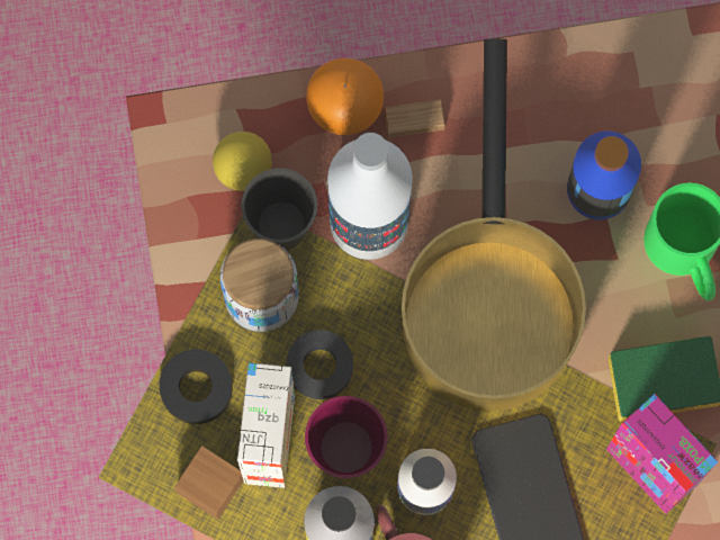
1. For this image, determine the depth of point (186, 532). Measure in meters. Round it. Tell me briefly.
3.7 metres or so.
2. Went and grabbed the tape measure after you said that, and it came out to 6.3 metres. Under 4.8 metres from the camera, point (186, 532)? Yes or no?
no
